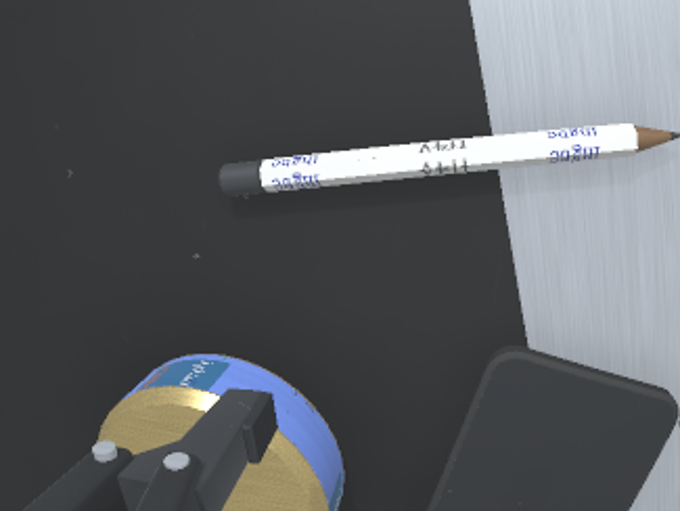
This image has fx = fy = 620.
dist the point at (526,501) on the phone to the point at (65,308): 18 centimeters
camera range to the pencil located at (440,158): 18 centimeters
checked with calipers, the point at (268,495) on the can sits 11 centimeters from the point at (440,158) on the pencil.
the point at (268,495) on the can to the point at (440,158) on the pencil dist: 11 centimeters
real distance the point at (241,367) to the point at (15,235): 10 centimeters
